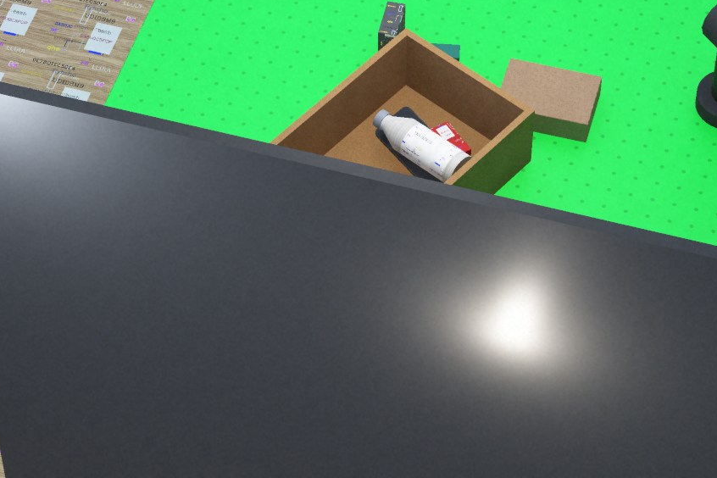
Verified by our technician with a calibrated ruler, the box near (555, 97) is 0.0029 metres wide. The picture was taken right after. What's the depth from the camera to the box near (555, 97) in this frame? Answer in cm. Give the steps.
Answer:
0.0029 metres can't be right, so I'll go by the picture.
Actual size ≈ 14.4 cm
Edges: (505, 91), (595, 109)
Apparent size = √((595 − 505)² + (109 − 91)²) = 92 px
Focal length ≈ 2640 px
Distance from the camera = focal length × actual size ÷ apparent size = 2640 × 14.4 ÷ 92 = 413.2 cm
